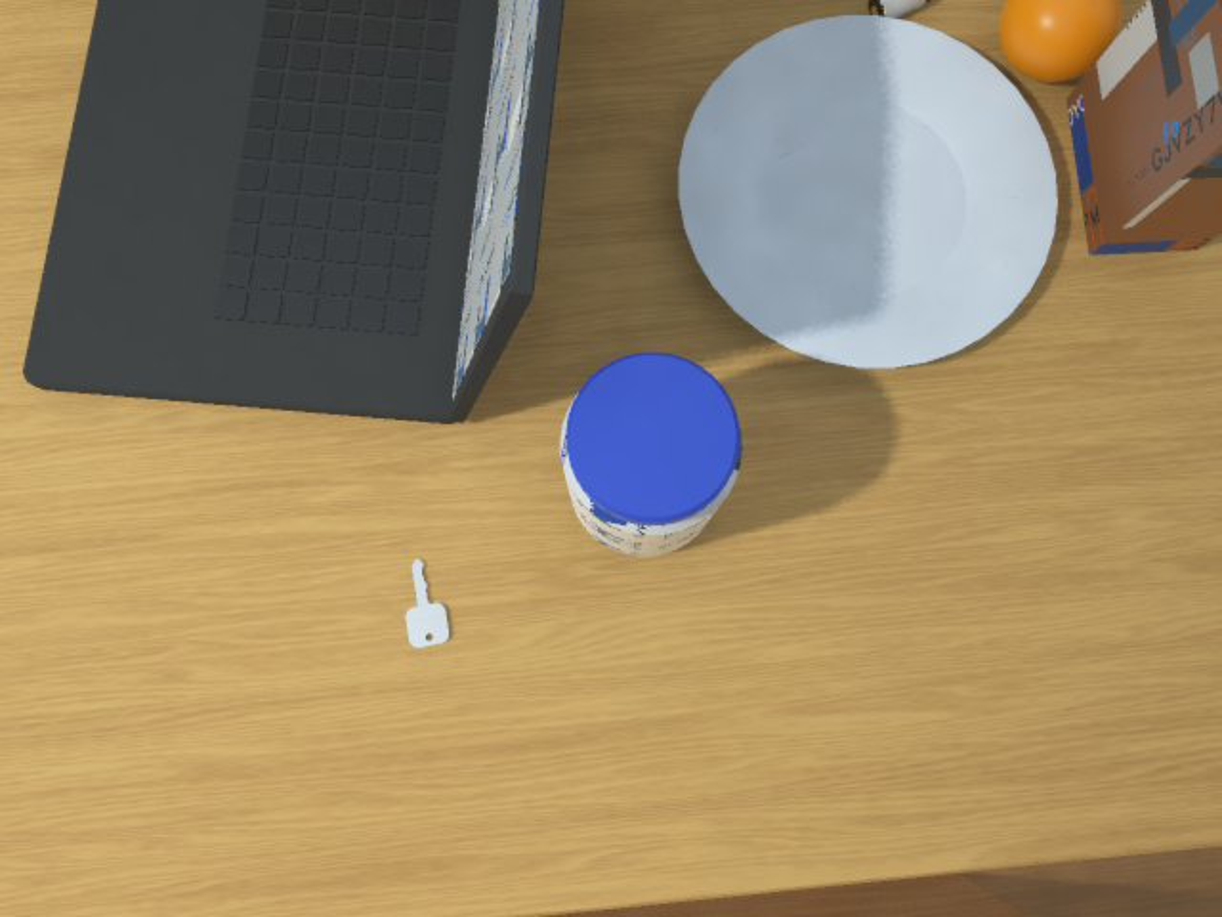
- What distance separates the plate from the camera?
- 22.6 in
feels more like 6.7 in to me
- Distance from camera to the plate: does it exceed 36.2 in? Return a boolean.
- False
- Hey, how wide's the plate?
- 8.2 in
